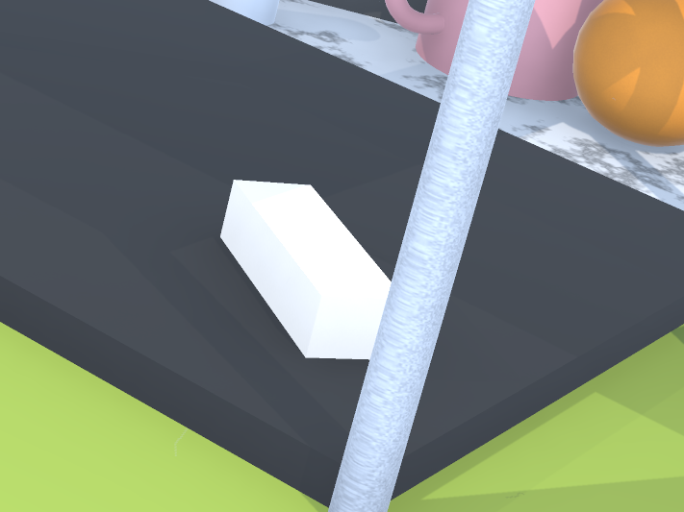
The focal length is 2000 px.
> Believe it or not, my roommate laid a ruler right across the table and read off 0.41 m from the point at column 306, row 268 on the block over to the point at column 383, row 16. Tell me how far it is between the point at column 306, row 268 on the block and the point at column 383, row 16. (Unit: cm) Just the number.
41
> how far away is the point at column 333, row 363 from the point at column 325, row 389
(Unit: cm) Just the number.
1.9
